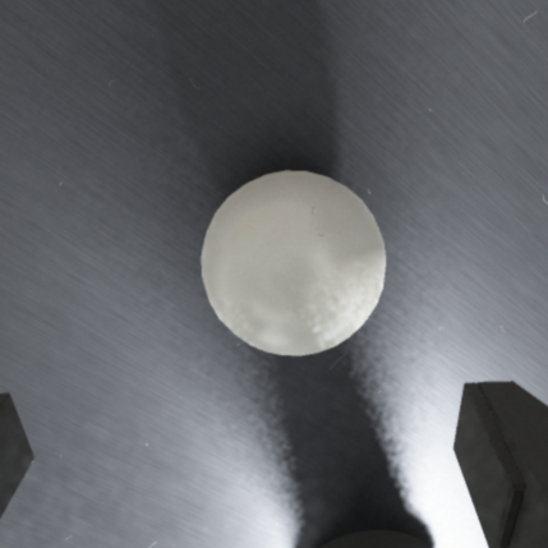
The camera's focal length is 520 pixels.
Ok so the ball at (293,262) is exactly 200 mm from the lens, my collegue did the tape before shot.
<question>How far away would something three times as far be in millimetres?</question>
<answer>600 mm</answer>
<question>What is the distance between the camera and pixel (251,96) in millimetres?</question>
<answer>251 mm</answer>
